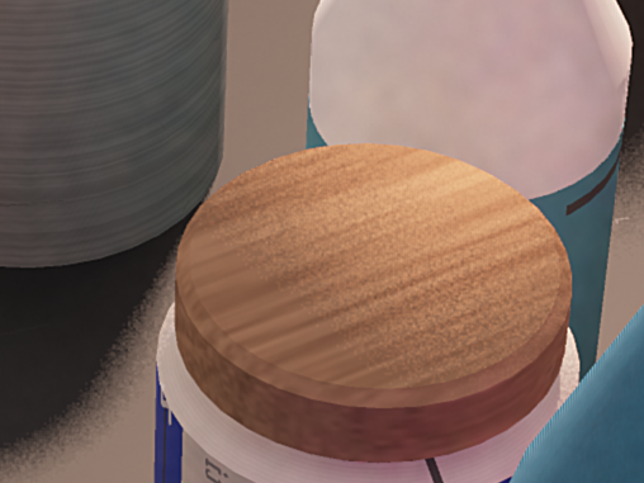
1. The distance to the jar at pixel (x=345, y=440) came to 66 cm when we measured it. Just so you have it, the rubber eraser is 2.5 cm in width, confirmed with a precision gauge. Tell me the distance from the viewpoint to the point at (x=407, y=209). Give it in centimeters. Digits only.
68.9
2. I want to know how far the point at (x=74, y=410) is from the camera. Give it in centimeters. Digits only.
83
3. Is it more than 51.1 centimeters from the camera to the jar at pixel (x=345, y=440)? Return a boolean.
true
